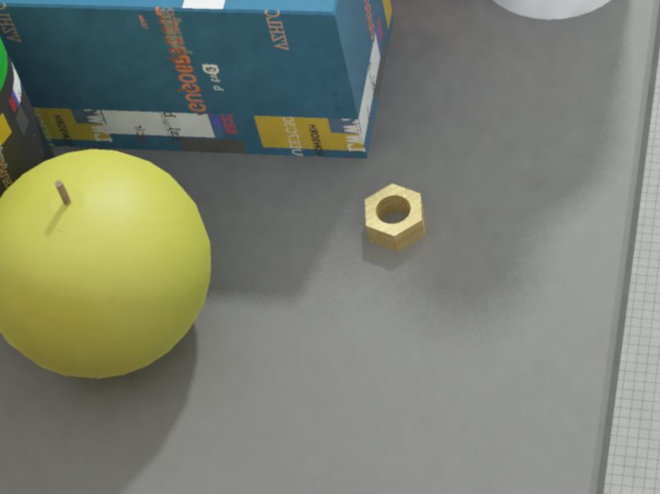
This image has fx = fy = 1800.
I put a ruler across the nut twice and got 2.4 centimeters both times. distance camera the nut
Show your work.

Real span = 2.4 cm, as given
Opposite edges: (366, 219), (424, 216)
Apparent span = sqrt((424 - 366)^2 + (219 - 216)^2) = 58 px
Depth = focal length * real span / apparent span = 1800 * 2.4 / 58 = 74.5 cm
